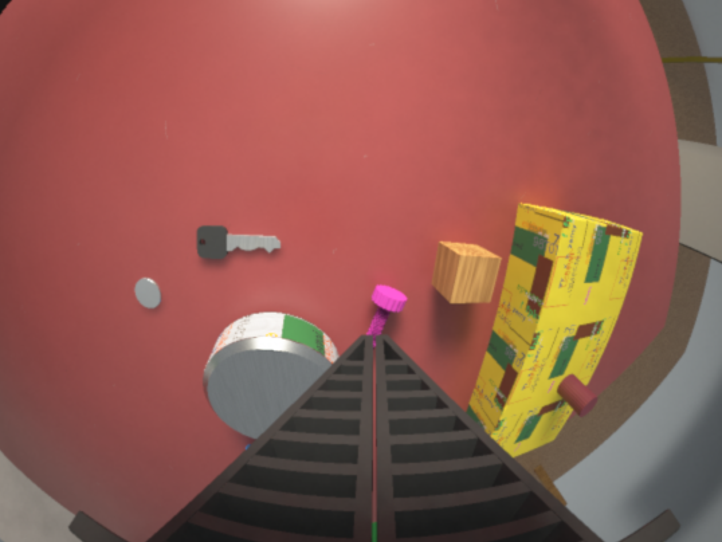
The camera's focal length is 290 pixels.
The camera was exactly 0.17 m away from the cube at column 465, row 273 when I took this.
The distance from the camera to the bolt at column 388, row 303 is 0.181 m.
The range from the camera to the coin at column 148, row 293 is 0.167 m.
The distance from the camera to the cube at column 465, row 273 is 0.17 m.
